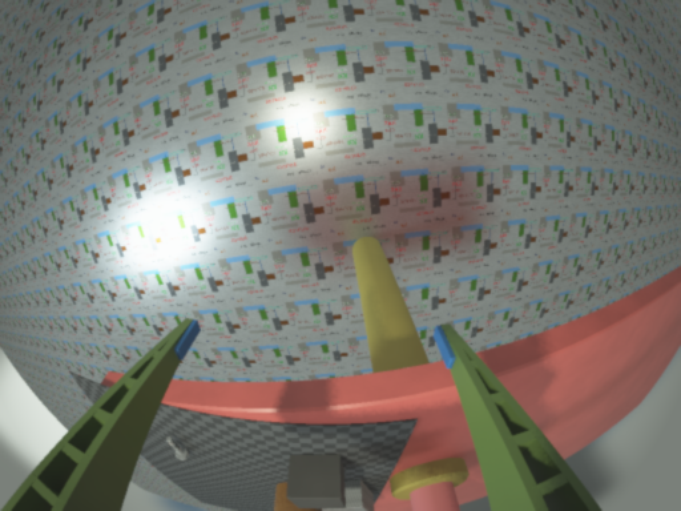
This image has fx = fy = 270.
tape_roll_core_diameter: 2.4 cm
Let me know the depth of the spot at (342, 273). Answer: 84.6 cm
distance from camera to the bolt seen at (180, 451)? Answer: 17.9 cm
